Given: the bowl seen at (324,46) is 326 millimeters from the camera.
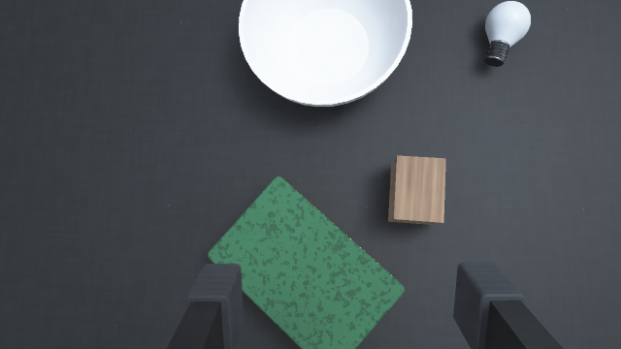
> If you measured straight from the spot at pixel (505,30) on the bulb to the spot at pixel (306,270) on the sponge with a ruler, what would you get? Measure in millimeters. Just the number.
215
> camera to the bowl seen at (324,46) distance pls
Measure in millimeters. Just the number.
326
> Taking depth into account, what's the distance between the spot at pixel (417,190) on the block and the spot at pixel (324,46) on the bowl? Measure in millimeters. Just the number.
137
